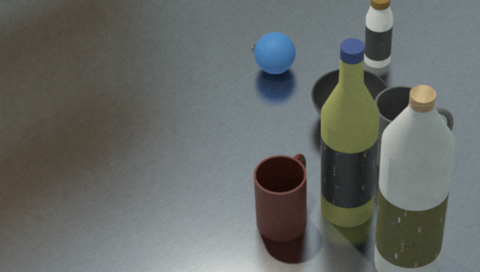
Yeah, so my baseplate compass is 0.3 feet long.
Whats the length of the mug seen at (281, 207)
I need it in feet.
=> 0.4
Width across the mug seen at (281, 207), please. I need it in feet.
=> 0.2
